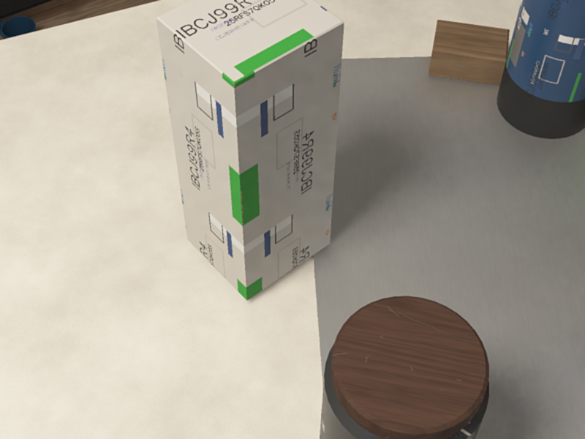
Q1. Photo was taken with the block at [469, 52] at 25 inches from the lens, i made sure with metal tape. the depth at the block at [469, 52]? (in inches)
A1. 25 inches.

